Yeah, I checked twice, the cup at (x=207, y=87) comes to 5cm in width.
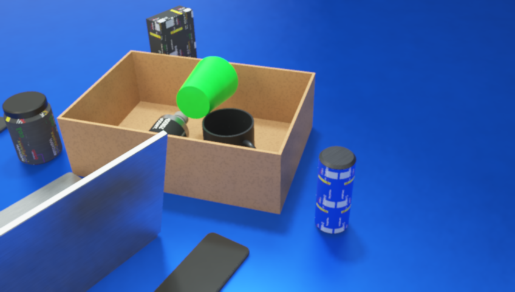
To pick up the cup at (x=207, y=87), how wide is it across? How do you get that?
Actual size = 5.0 cm (given)
Answer: 5.0 cm
